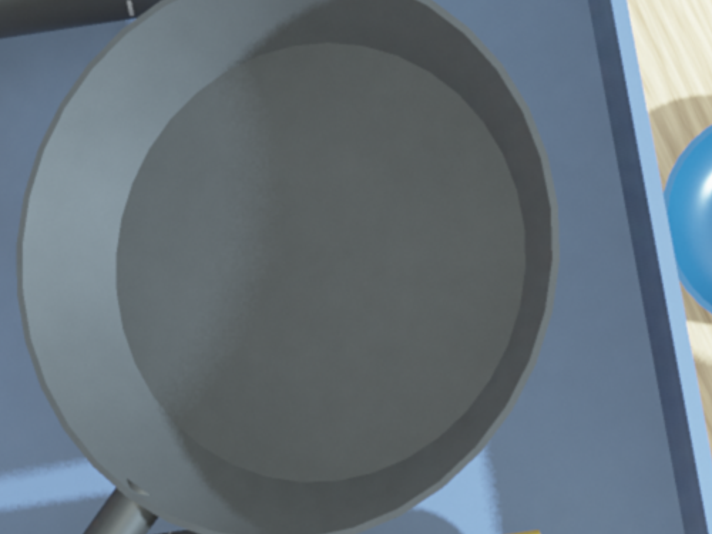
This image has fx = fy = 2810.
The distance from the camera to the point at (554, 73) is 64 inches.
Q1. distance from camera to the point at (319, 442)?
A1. 58.7 inches

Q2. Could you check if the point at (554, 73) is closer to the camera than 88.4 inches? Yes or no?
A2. yes

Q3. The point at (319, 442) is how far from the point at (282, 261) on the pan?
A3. 3.9 inches

